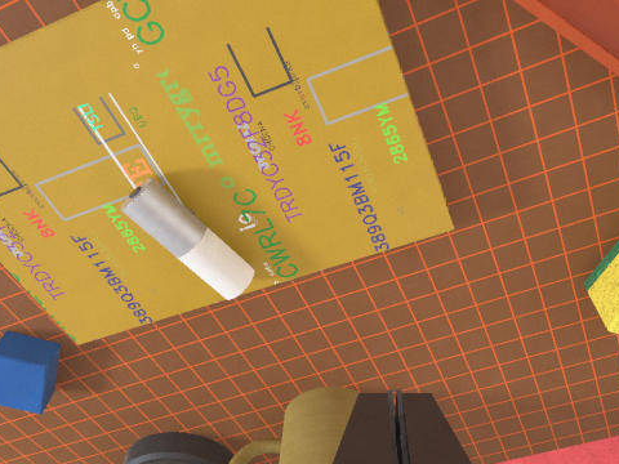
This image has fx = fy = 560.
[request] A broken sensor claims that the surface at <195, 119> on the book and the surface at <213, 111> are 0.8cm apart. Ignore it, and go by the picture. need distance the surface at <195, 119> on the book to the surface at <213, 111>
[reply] 0.9cm.
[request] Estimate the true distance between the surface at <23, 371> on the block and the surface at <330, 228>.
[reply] 22.3cm.
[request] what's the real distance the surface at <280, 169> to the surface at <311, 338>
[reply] 13.8cm.
